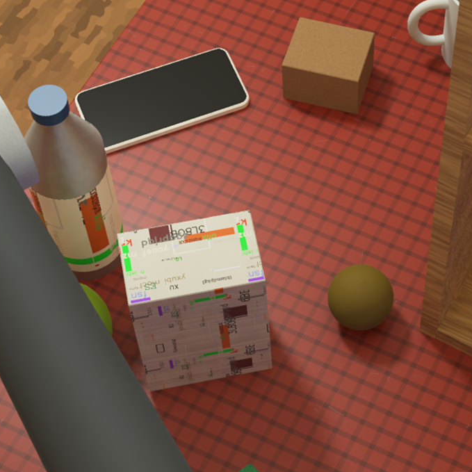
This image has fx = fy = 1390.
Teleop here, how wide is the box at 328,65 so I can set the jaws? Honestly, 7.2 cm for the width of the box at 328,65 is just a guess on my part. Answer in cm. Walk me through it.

Distance from the camera ≈ 130.6 cm
Endpoints: (285, 55), (370, 74)
Apparent span = √((370 − 285)² + (74 − 55)²) = 87 px
Physical span = distance from the camera × apparent span ÷ focal length = 130.6 × 87 ÷ 1390 = 8.2 cm
